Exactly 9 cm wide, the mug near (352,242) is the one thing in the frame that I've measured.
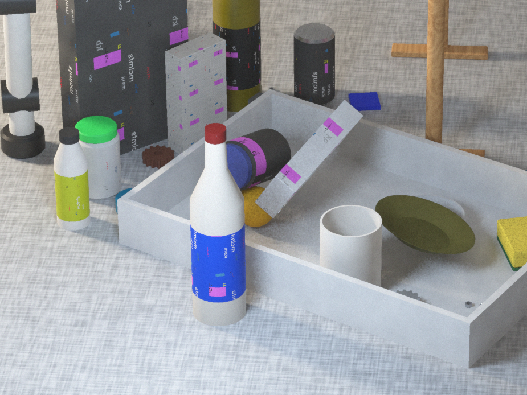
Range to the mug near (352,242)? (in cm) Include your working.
Real size = 9.0 cm (your figure)
Edges: (320, 246), (381, 246)
Apparent size = 381 − 320 = 61 px
Focal length ≈ 2780 px
Distance from the camera = focal length × real size ÷ apparent size = 2780 × 9.0 ÷ 61 = 410.2 cm
